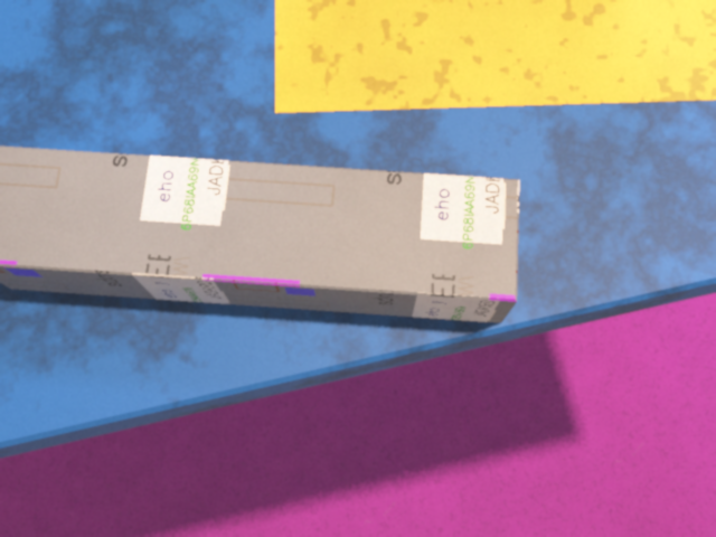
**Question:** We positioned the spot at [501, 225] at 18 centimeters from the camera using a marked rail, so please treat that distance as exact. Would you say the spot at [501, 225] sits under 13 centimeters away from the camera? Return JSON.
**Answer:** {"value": false}

